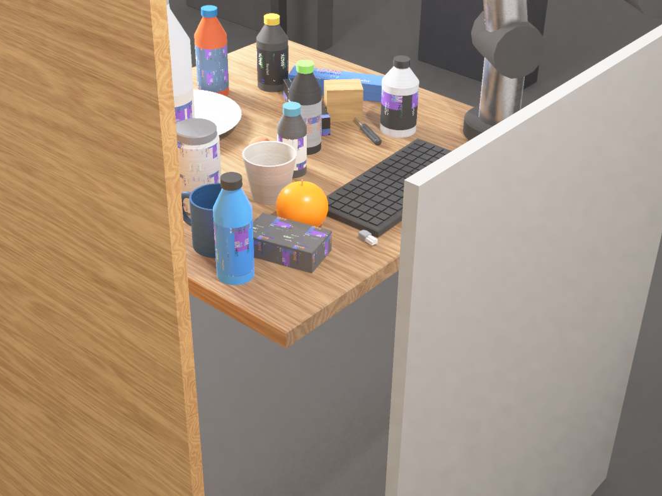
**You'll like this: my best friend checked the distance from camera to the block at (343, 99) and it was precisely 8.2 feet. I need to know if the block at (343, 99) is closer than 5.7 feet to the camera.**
No

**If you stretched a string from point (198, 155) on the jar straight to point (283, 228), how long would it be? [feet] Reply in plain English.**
Measured point to point, point (198, 155) on the jar and point (283, 228) are 0.8 feet apart.

